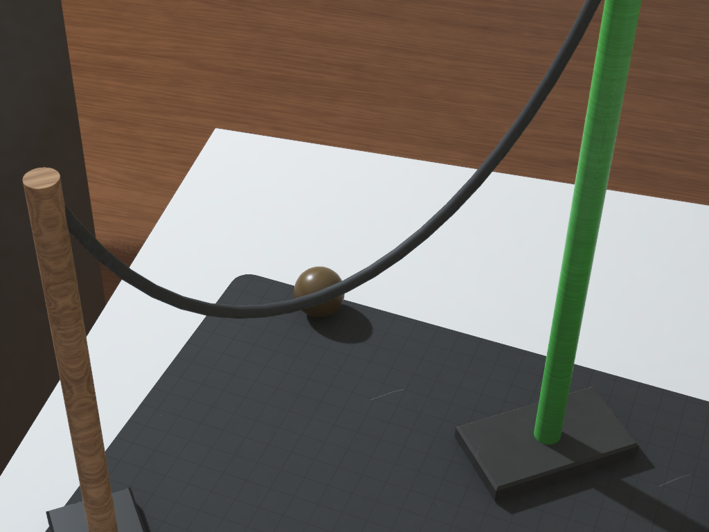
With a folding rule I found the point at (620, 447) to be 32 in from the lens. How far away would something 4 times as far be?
128 in
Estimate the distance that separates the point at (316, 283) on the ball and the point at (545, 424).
8 in
